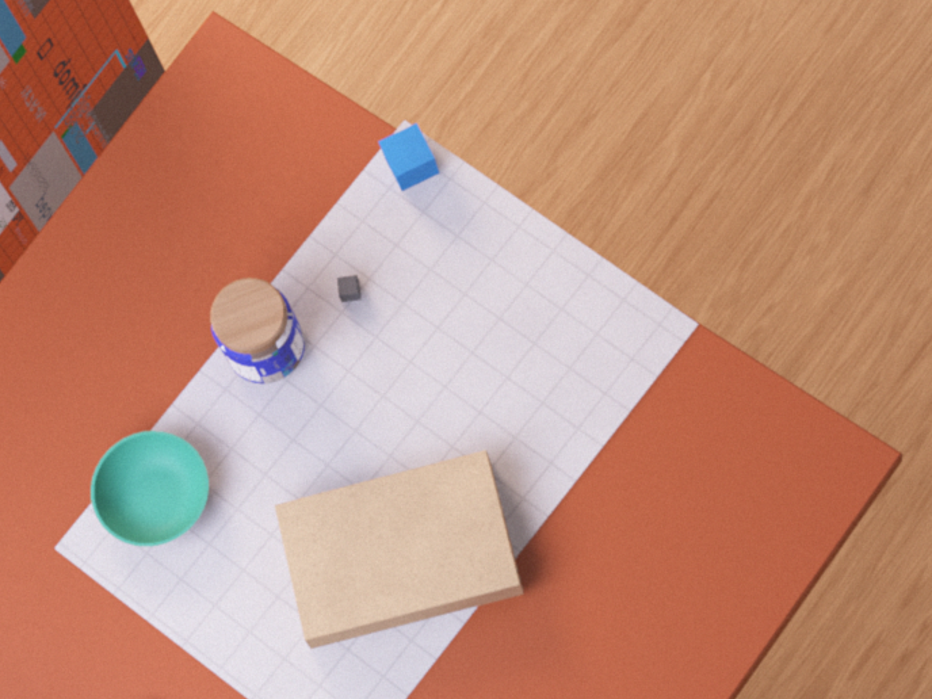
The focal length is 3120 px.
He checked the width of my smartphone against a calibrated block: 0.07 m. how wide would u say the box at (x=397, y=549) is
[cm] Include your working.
Distance from the camera ≈ 274.6 cm
Edges: (379, 479), (415, 620)
Size in the image = √((415 − 379)² + (620 − 479)²) = 146 px
Real size = distance from the camera × size in the image / focal length = 274.6 × 146 / 3120 = 12.8 cm
